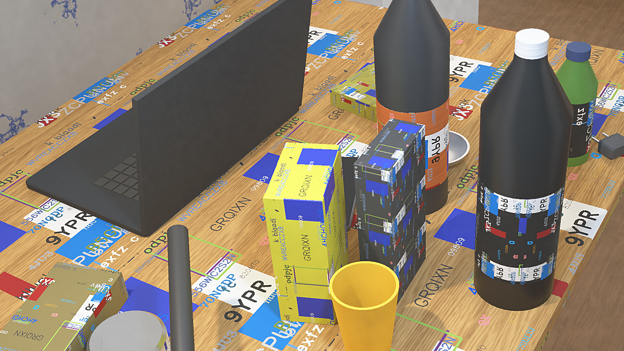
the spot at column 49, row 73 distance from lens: 132 cm
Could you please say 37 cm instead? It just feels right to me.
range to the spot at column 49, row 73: 132 cm
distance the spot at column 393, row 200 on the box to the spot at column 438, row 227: 21 cm
